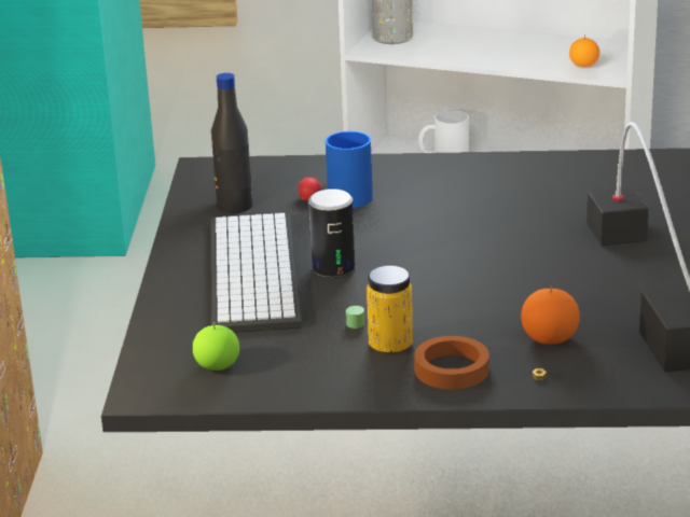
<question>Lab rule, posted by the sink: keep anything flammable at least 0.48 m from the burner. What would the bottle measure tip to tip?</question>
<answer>~0.24 m</answer>
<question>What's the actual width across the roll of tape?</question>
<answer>~0.1 m</answer>
